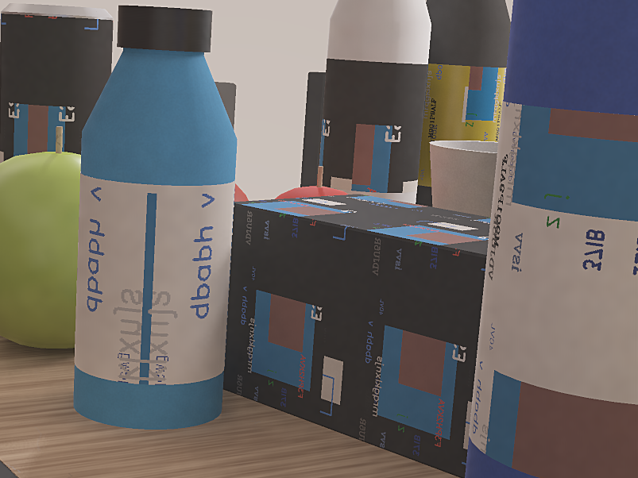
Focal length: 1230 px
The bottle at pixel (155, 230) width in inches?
~1.9 in
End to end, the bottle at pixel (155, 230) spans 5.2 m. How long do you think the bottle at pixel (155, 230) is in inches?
It looks closer to 5.2 in, so I'd double-check that 5.2 m.
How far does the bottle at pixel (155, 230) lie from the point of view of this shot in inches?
~15 in
